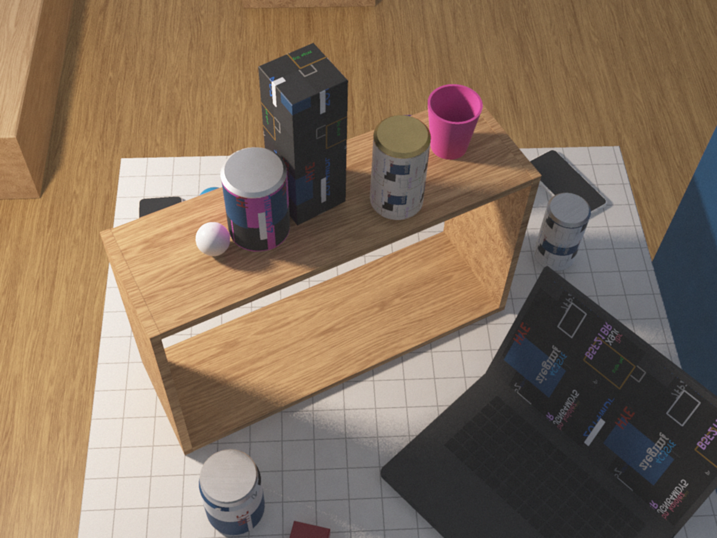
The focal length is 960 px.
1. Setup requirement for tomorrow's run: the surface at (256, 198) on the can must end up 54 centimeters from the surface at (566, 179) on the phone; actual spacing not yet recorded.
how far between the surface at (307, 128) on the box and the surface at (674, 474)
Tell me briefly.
About 65.8 centimeters, straight-line.
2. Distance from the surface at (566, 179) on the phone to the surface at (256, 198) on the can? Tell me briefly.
Approximately 73.6 centimeters.
